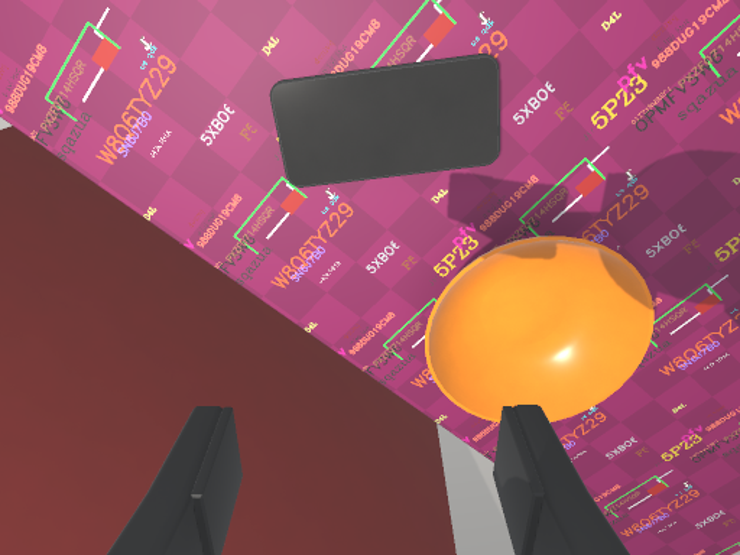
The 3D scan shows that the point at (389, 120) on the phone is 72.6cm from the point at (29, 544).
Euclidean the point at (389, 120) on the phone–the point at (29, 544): 72.6cm
